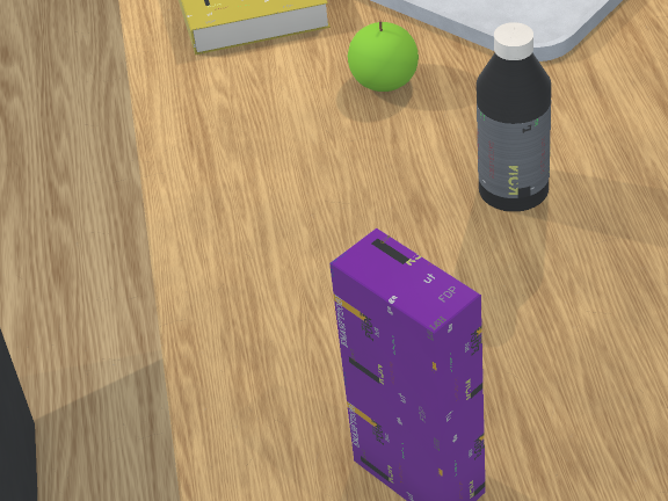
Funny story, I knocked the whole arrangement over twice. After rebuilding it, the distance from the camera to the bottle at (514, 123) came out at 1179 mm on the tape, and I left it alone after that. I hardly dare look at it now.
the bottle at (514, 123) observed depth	1179 mm
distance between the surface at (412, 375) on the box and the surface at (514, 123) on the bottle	315 mm
